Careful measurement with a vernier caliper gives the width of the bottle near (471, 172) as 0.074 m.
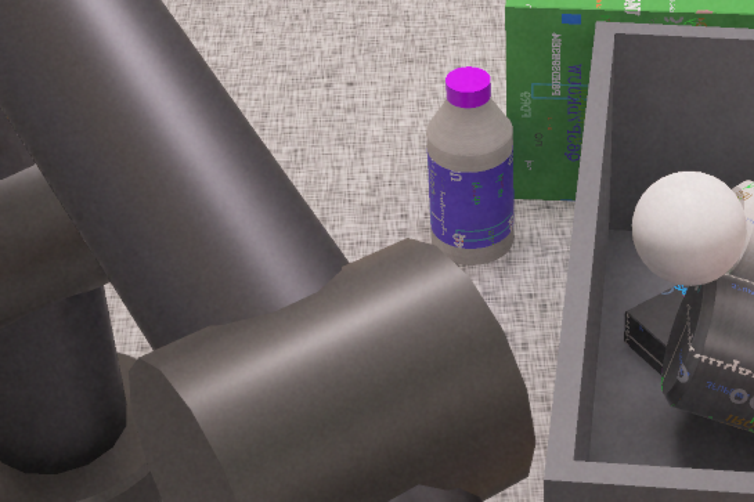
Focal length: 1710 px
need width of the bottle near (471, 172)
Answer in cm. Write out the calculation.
Actual size ≈ 7.4 cm (given)
So the width is 7.4 cm.
